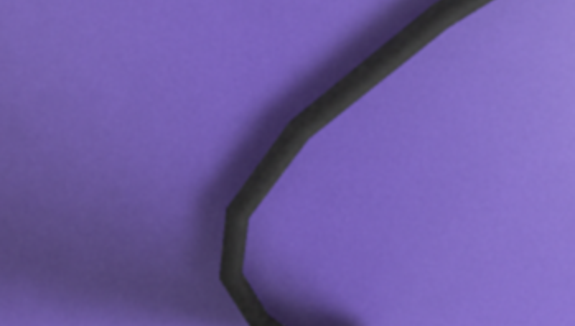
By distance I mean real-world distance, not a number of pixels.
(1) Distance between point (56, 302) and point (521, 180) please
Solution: 10 centimetres
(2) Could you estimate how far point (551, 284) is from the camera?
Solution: 14.3 centimetres
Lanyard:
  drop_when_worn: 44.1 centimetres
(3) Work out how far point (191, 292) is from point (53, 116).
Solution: 4.6 centimetres
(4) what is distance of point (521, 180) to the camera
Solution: 12.9 centimetres
